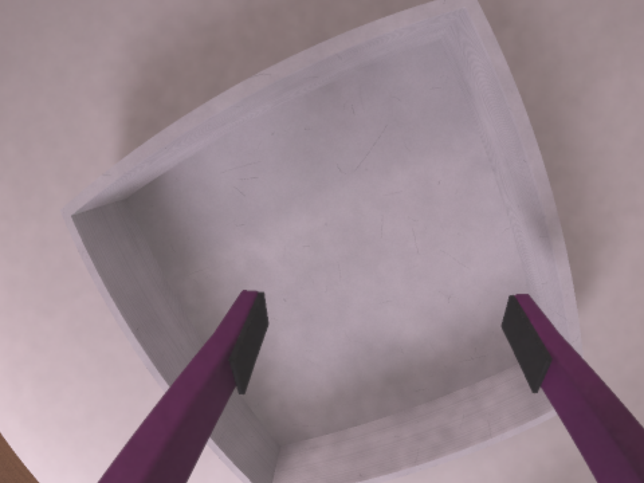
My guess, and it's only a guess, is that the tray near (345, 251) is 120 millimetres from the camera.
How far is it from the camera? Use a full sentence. The camera is separated from the tray near (345, 251) by 163 millimetres.
